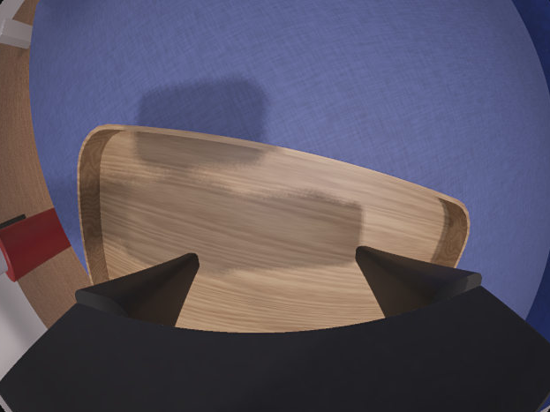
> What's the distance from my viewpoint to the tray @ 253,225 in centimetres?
11.7 centimetres.
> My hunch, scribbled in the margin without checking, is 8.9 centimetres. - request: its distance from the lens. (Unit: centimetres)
11.7 centimetres.
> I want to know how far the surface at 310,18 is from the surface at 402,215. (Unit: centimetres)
13.1 centimetres.
